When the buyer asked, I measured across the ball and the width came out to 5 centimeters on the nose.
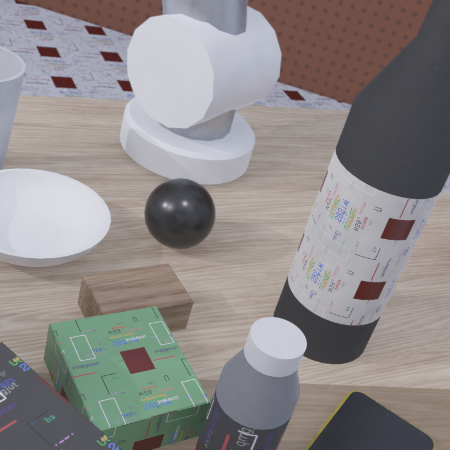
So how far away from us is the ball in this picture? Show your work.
Actual size ≈ 5.0 cm (given)
Opposite edges: (155, 188), (205, 238)
Size in pixels = √((205 − 155)² + (238 − 188)²) = 71 px
Focal length ≈ 730 px
Distance = focal length × actual size ÷ size in pixels = 730 × 5.0 ÷ 71 = 51.4 cm
